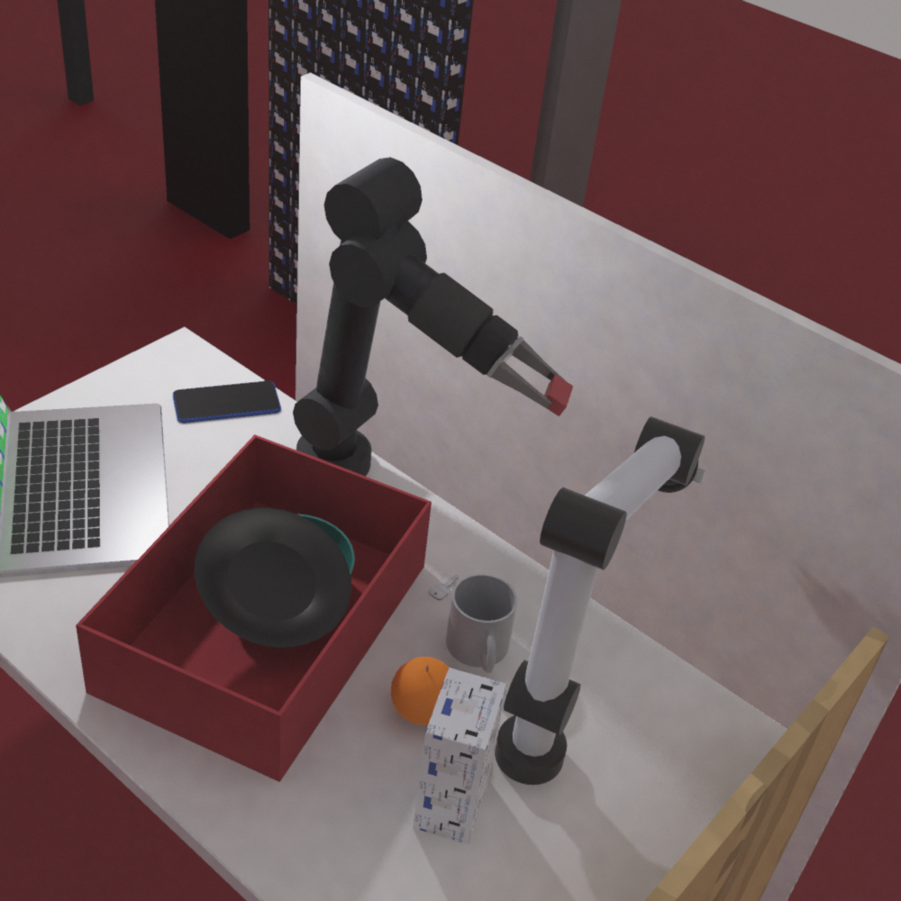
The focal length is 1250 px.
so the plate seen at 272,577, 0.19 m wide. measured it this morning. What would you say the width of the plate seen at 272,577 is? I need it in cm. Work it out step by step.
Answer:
True size = 19.0 cm (your figure)
Answer: 19.0 cm
